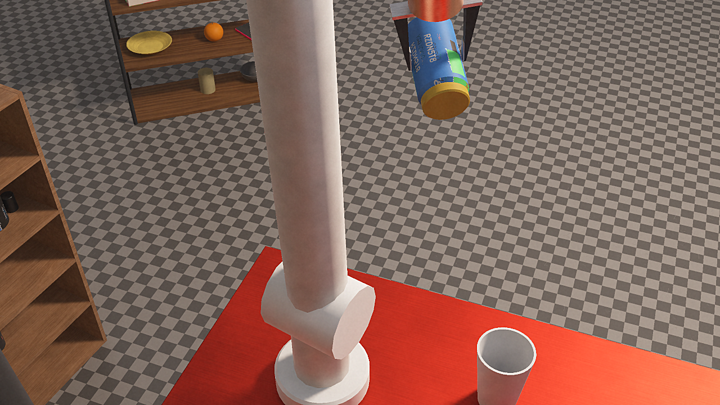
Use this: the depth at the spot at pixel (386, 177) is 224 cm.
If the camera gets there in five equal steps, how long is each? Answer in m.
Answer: 0.448 metres
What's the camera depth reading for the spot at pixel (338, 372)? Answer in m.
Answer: 0.925 metres
